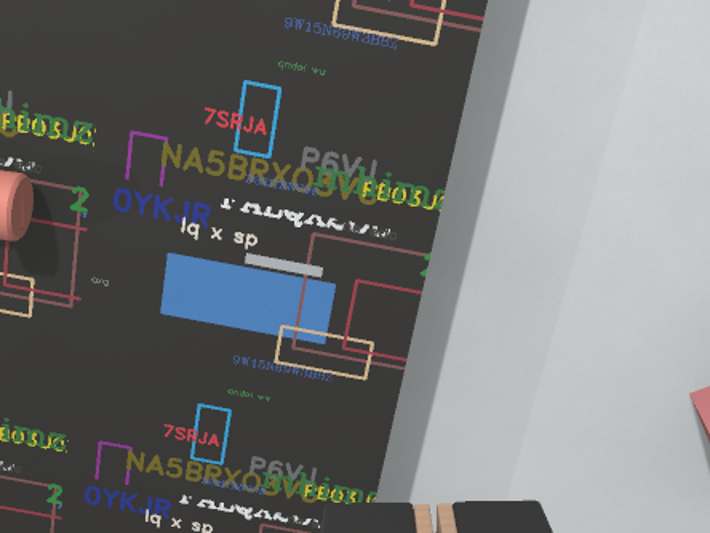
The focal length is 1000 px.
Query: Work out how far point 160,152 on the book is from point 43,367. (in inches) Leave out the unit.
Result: 2.5
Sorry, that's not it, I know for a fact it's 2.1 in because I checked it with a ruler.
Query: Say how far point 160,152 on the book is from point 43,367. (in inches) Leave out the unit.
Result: 2.1
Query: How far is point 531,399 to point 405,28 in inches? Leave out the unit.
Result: 3.6
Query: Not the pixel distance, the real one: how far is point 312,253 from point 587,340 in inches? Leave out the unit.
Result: 2.6
